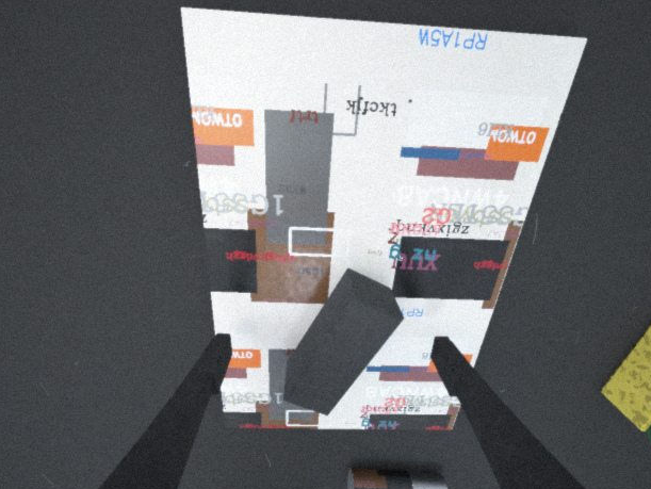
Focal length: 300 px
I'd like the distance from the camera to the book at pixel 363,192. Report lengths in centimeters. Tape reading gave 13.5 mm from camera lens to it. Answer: I think there's been a mix-up: it looks like 13.5 cm, not 13.5 mm.
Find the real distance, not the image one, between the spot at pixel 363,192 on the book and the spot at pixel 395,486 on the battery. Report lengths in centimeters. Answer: Approx. 21.6 cm
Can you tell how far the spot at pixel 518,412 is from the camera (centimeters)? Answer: Approx. 21.2 cm
